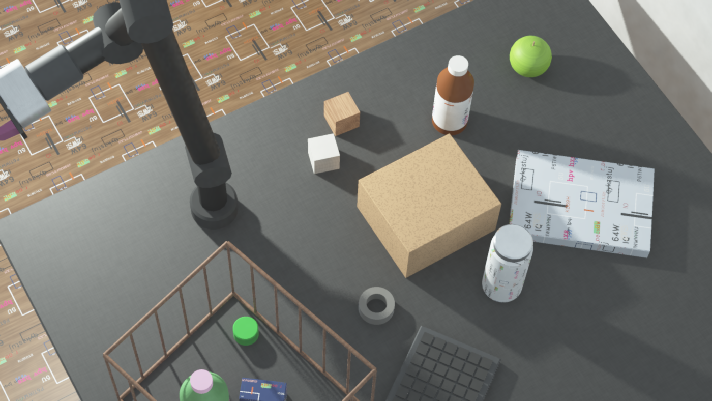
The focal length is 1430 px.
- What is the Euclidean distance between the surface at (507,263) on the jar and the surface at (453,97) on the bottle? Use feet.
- around 1 foot
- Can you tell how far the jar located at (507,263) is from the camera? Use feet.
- around 6.8 feet
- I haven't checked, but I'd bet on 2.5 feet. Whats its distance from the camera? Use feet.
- around 6.8 feet
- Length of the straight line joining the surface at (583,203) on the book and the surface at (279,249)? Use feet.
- around 1.6 feet
